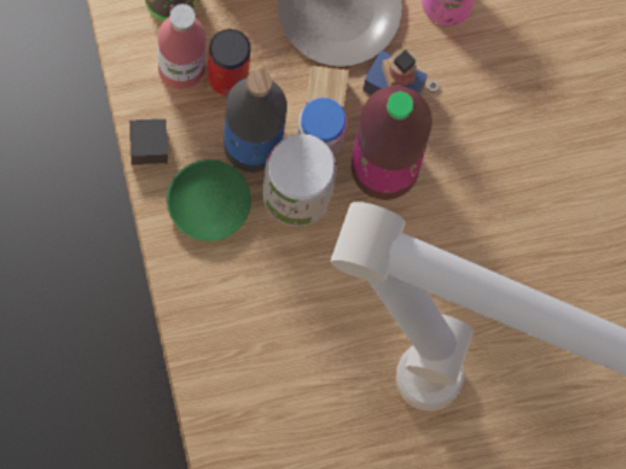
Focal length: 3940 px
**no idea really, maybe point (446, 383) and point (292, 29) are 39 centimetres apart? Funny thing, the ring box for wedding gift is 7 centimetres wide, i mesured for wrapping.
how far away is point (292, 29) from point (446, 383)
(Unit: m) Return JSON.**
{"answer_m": 0.55}

